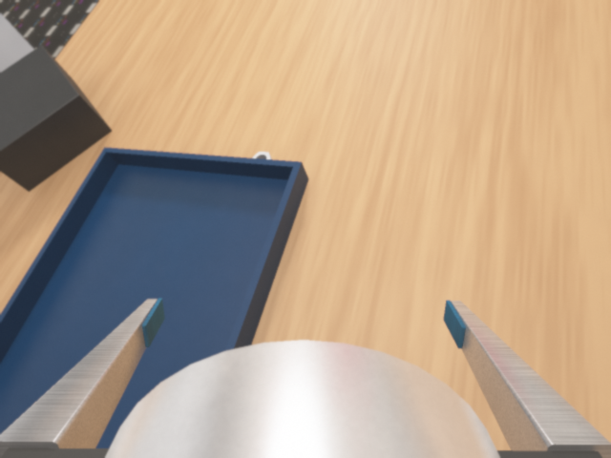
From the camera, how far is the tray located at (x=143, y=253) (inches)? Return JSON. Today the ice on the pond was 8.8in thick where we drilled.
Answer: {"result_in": 10.9}
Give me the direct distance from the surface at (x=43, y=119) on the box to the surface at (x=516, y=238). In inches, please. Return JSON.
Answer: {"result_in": 13}
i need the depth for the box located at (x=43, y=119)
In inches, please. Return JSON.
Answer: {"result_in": 12.5}
